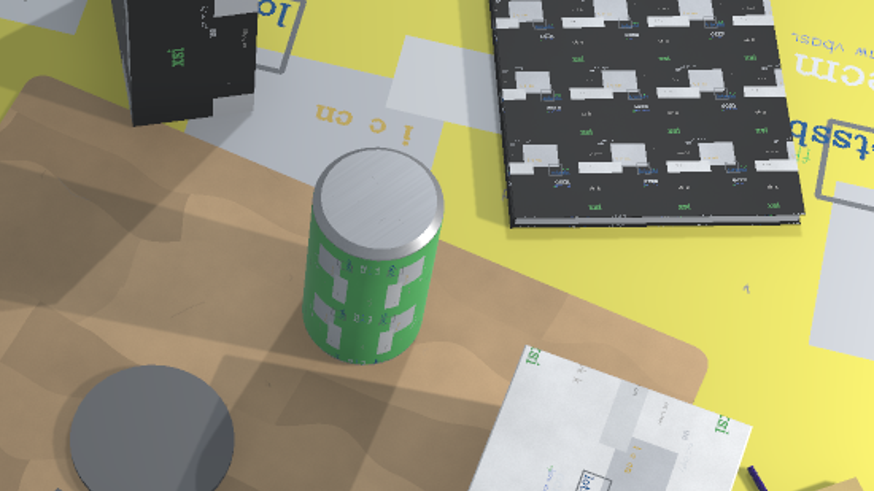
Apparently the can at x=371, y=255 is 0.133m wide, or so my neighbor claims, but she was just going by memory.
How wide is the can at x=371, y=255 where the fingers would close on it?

0.064m.

